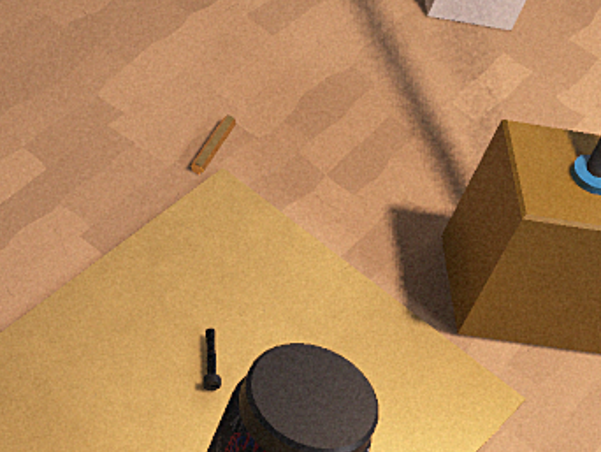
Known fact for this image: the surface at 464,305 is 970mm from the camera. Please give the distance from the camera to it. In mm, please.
970 mm.
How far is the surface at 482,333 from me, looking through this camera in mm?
975 mm.
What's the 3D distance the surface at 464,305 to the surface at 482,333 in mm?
18 mm.
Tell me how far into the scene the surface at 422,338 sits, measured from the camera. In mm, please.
964 mm.
